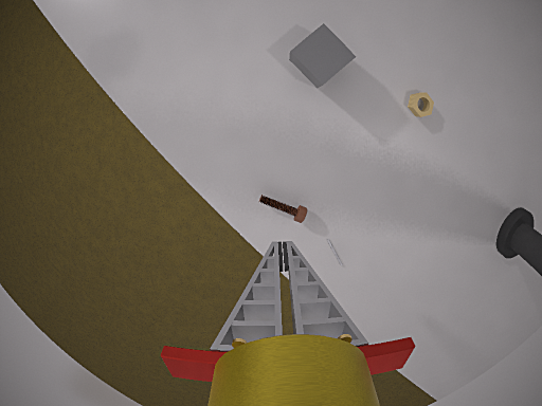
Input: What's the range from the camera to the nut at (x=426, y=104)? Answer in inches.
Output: 9
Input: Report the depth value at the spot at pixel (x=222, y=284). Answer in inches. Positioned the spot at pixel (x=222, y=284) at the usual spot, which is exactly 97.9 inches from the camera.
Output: 97.9
